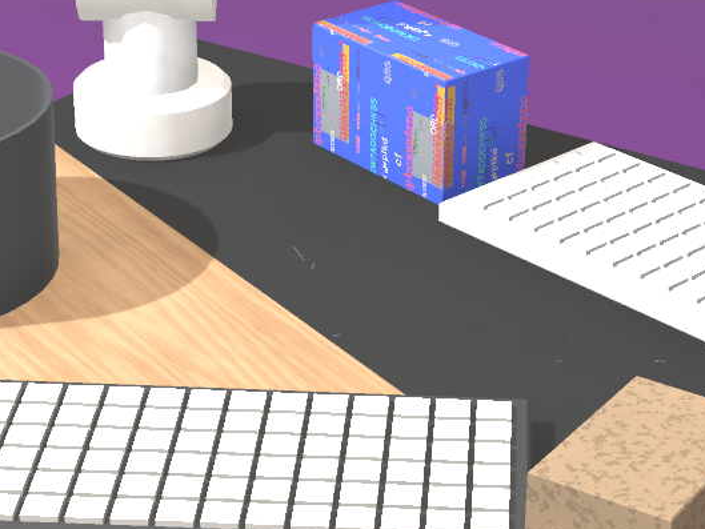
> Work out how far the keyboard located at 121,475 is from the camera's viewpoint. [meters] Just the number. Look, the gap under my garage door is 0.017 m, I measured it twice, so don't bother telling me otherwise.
0.958
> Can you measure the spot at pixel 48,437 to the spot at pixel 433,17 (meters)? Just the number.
0.423
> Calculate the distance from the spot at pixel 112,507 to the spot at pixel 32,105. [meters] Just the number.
0.313
